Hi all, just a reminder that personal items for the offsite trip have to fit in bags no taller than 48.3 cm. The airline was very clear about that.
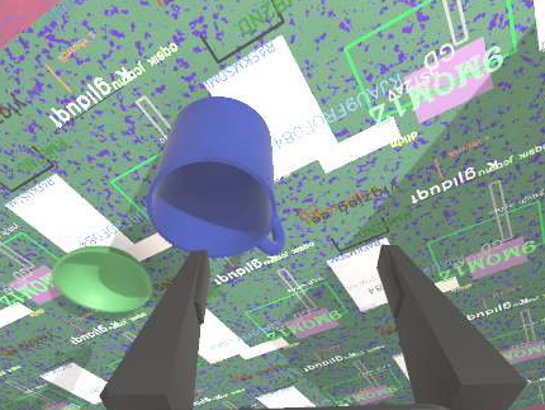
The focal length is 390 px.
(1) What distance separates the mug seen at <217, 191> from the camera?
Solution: About 30.8 cm.
